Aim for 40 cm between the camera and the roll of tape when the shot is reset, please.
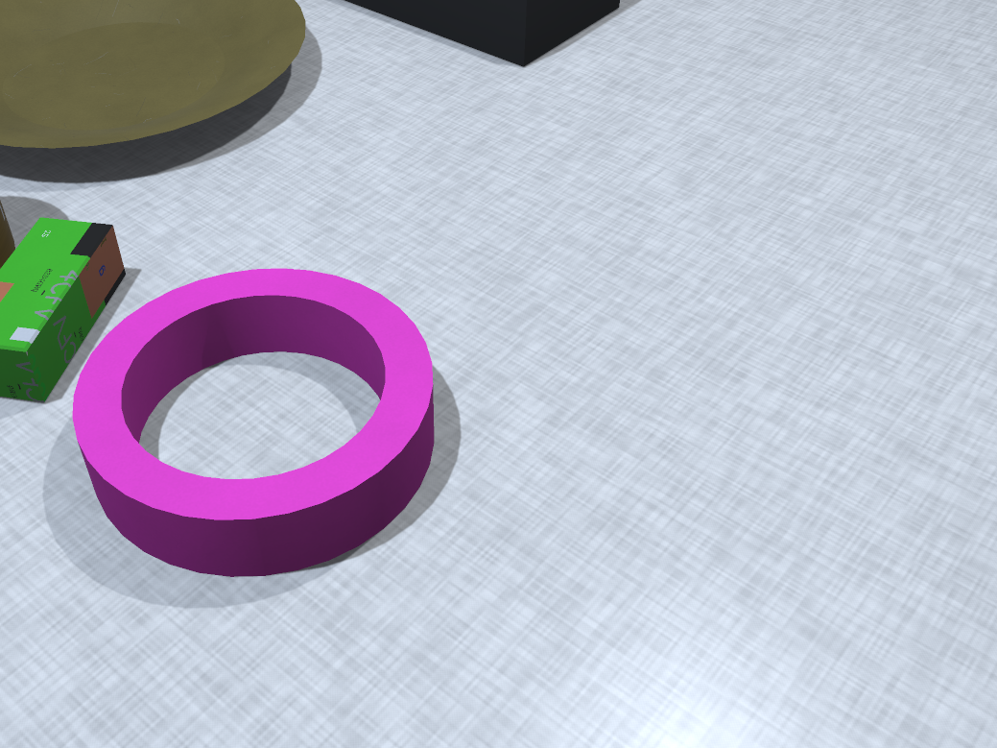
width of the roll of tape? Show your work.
Depth: about 30.1 cm
Endpoints: (82, 451), (433, 393)
Size in pixels = sqrt((433 - 82)^2 + (451 - 393)^2) = 356 px
Focal length: about 1090 px
Actual size = depth * size in pixels / focal length = 30.1 * 356 / 1090 = 9.8 cm
